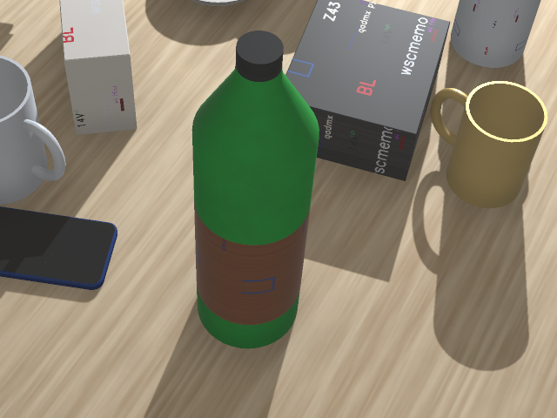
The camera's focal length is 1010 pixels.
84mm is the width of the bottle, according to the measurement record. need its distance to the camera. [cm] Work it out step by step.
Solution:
Real span = 8.4 cm, as given
Edges: (194, 189), (312, 189)
Span in the image = 312 - 194 = 118 px
Depth = focal length * real span / span in the image = 1010 * 8.4 / 118 = 71.9 cm
